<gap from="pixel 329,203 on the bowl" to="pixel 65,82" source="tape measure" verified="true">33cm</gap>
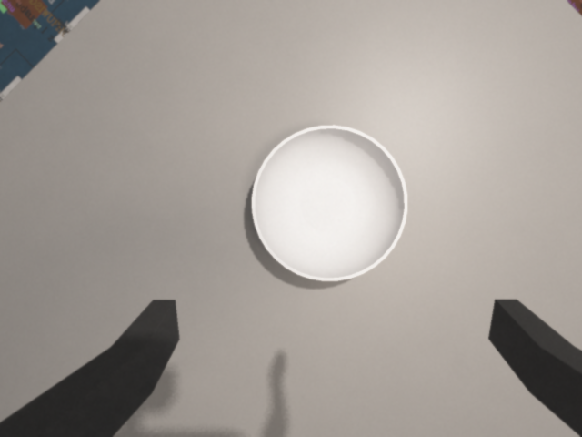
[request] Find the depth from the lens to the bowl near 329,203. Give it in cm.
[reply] 42.9
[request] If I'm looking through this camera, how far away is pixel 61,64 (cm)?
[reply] 45.1
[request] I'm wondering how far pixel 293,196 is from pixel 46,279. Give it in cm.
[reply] 29.8
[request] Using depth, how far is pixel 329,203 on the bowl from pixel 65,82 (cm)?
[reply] 33
